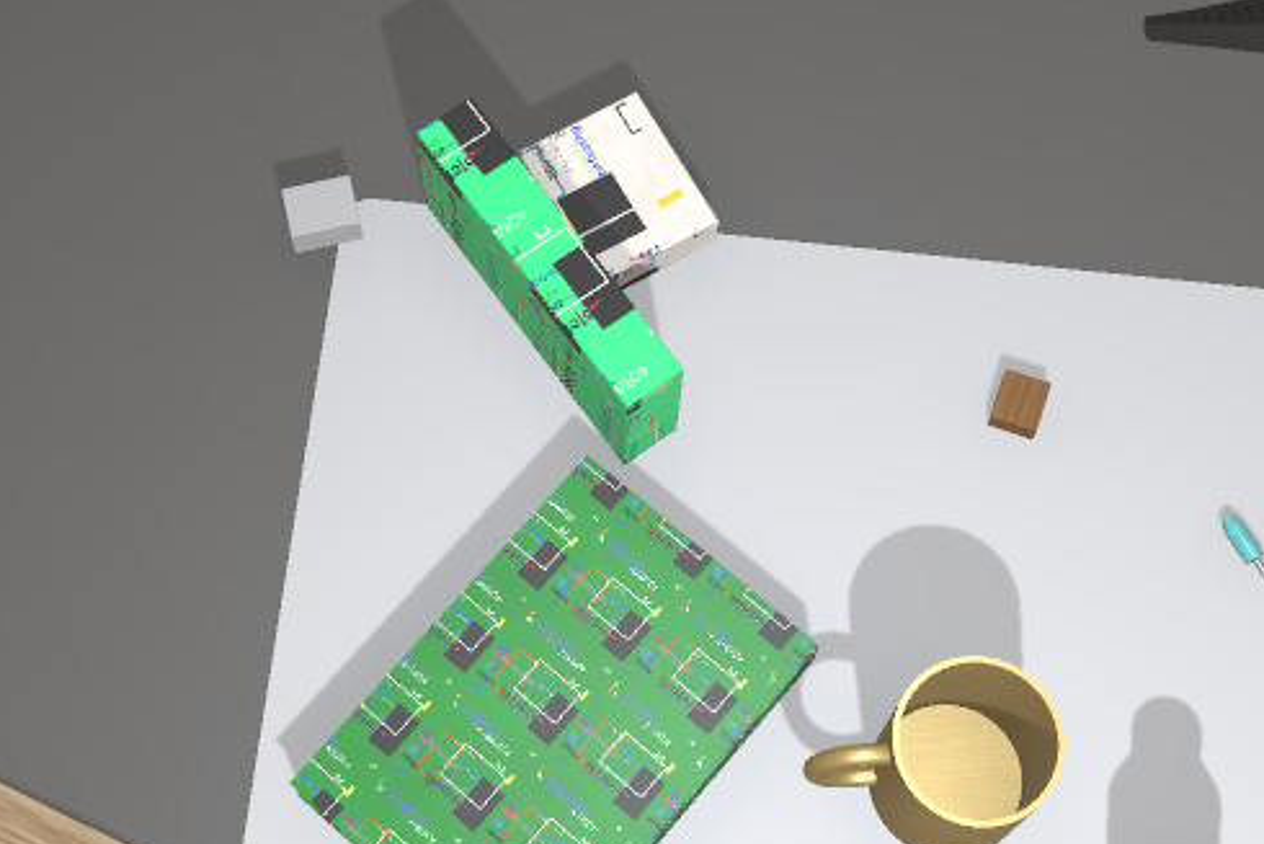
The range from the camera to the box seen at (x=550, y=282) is 113 centimeters.
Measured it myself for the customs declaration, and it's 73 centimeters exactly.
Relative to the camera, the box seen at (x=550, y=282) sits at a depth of 73 centimeters.
